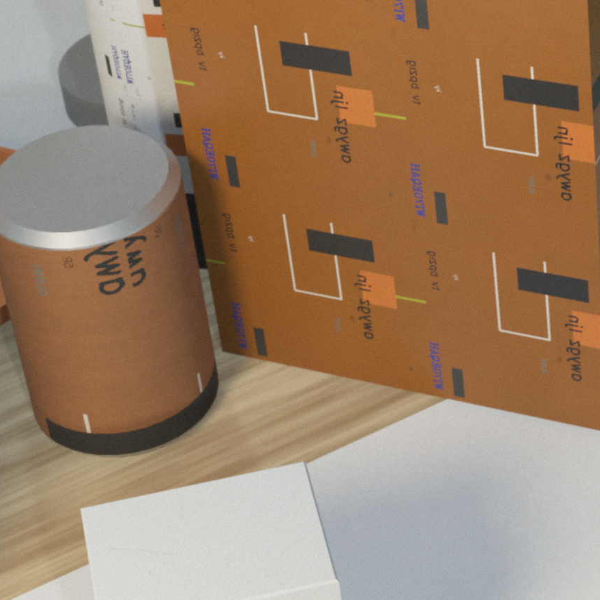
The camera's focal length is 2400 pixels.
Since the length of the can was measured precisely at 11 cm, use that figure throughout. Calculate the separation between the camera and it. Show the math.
Actual span = 11.0 cm, as given
Opposite edges: (67, 129), (146, 452)
Span in pixels = sqrt((146 - 67)^2 + (452 - 129)^2) = 333 px
Distance from the camera = focal length * actual span / span in pixels = 2400 * 11.0 / 333 = 79.3 cm
